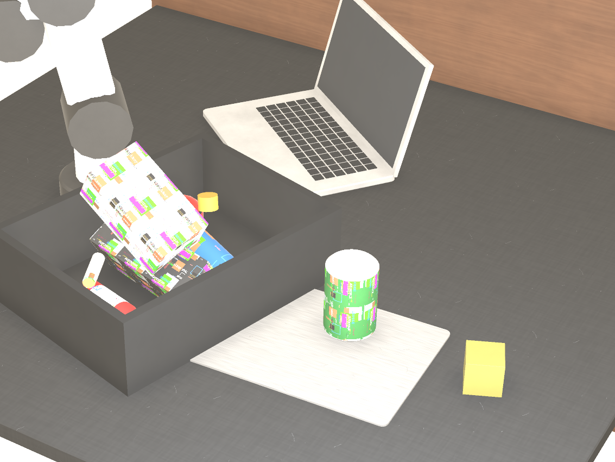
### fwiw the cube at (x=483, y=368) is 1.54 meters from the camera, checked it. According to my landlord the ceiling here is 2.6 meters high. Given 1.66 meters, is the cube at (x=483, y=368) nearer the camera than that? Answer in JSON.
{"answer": true}

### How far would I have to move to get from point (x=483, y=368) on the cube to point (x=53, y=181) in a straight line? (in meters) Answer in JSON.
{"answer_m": 0.68}

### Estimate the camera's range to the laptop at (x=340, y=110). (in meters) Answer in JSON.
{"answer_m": 2.05}

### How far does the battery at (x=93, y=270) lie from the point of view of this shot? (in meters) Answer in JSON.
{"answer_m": 1.65}

